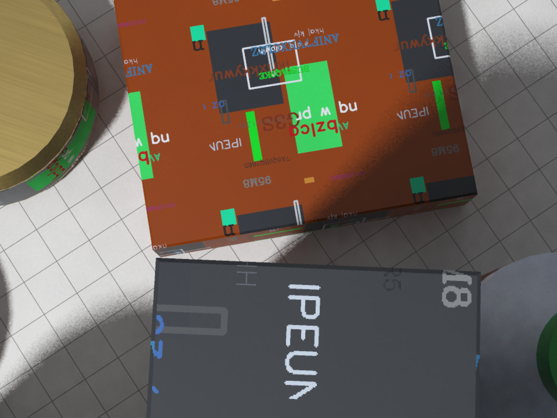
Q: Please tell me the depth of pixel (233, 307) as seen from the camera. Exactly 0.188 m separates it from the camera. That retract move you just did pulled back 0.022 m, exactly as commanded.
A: You said it's 0.188 m.
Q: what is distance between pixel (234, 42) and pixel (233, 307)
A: Straight line: 0.218 m.
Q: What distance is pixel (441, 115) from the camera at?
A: It's 0.387 m away.
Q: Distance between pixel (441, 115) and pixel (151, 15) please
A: 0.112 m
